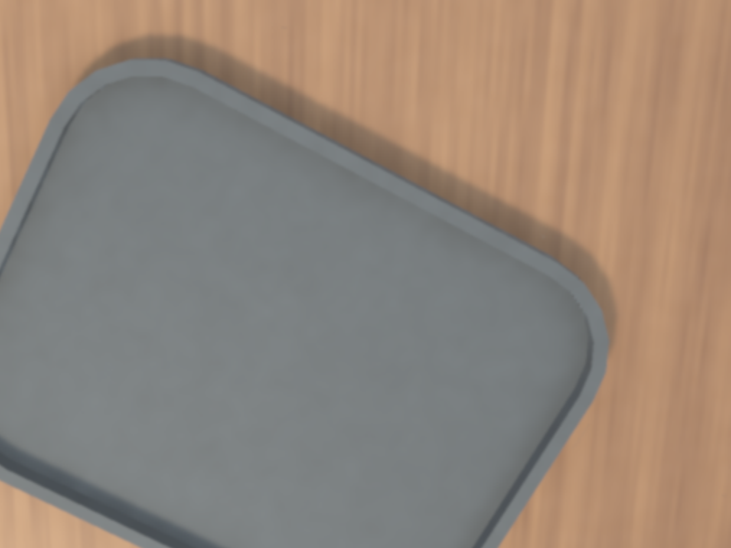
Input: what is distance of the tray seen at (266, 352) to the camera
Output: It's roughly 33.8 cm from the lens.
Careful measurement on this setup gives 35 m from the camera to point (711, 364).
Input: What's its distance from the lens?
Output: I think there's been a mix-up: it looks like 34.7 cm, not 35 m.
